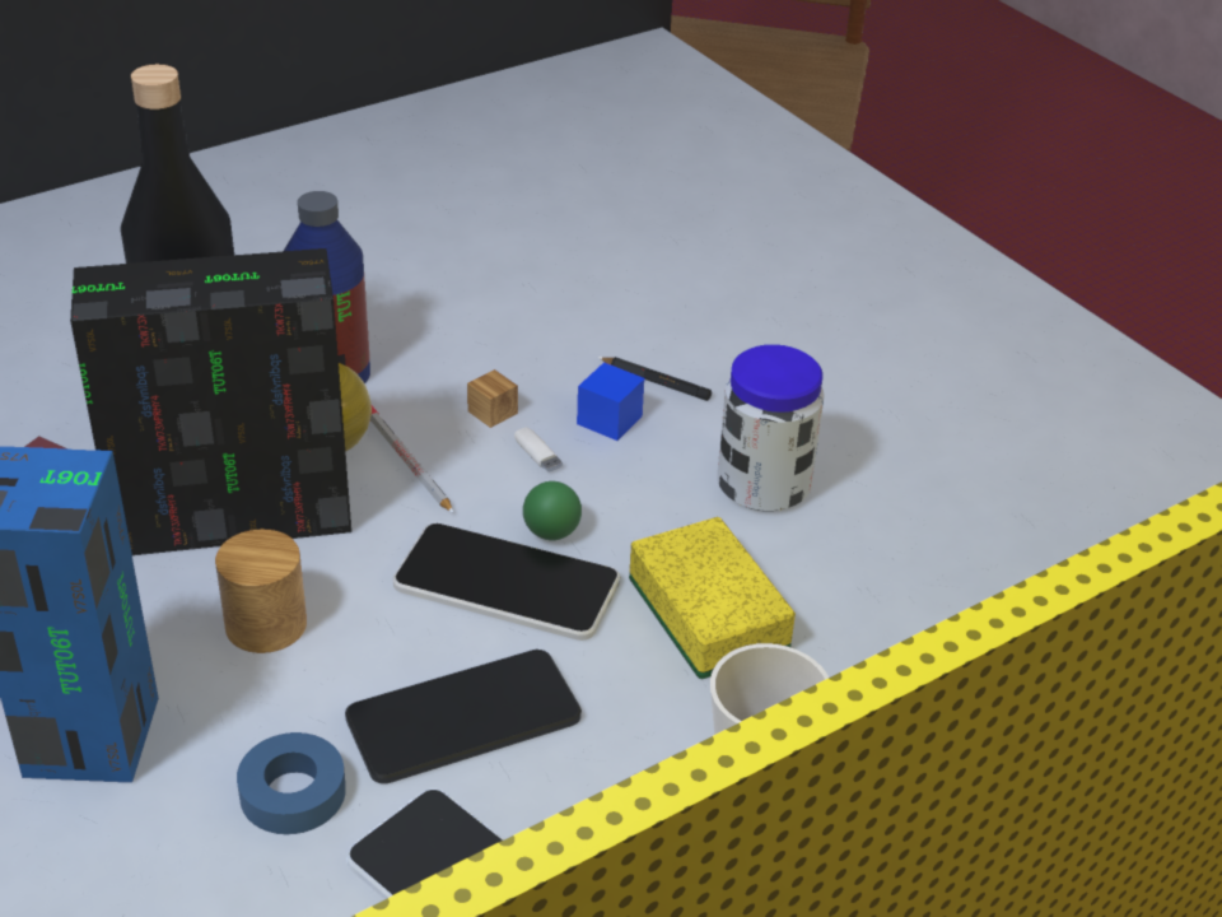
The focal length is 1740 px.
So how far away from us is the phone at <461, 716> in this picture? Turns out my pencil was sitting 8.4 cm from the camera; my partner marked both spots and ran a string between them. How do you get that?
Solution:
Actual size ≈ 14.1 cm
Endpoints: (358, 747), (566, 682)
Size in the image = sqrt((566 - 358)^2 + (747 - 682)^2) = 218 px
Distance from the camera = focal length * actual size / size in the image = 1740 * 14.1 / 218 = 112.5 cm
